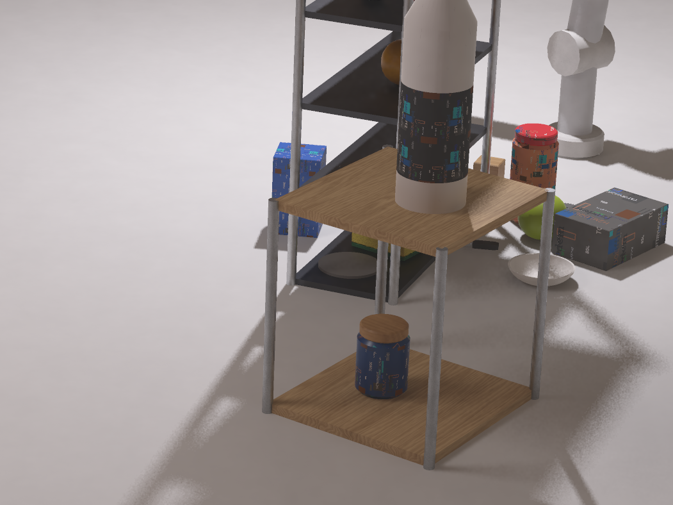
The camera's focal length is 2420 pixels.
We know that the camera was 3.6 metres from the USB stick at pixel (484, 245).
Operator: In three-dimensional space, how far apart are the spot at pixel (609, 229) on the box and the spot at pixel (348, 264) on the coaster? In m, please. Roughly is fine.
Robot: 0.4 metres
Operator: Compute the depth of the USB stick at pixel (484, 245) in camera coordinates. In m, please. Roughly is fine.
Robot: 3.6 metres
